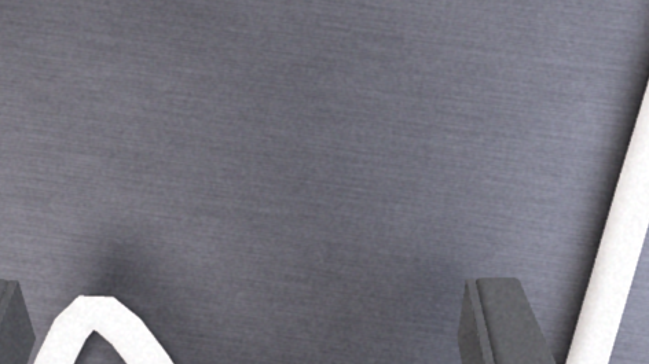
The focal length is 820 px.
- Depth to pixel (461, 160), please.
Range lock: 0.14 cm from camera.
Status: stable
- That 0.14 cm doesn't fit this picture. I'd estimate 0.139m.
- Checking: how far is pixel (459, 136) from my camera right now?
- 0.139m.
